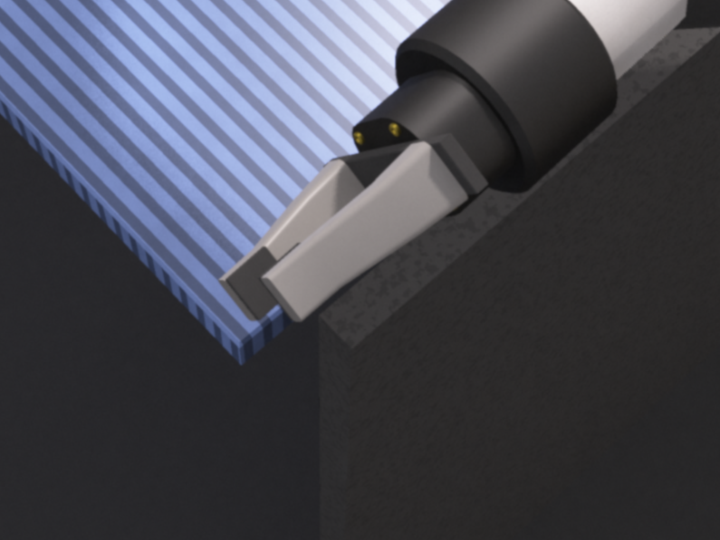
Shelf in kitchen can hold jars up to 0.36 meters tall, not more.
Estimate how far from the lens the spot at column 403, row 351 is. 0.812 meters.
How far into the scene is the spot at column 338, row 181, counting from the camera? The spot at column 338, row 181 sits about 0.698 meters away.
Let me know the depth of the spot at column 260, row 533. It's roughly 1.543 meters from the lens.
